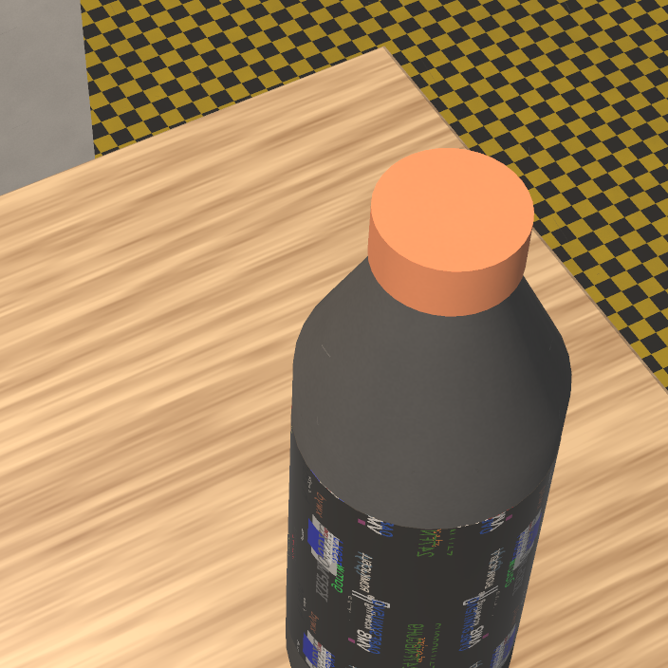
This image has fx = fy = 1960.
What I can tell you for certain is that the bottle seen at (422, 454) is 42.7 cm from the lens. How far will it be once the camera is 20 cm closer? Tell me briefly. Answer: That comes to 22.7 cm.
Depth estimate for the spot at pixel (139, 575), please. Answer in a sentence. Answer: The distance from the camera to the spot at pixel (139, 575) is 56 cm.
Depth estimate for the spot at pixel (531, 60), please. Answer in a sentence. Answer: The camera sees the spot at pixel (531, 60) at a depth of 179.1 cm.
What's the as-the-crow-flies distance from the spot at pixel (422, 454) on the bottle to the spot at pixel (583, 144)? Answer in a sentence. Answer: Going straight from the spot at pixel (422, 454) on the bottle to the spot at pixel (583, 144) covers 133.2 cm.
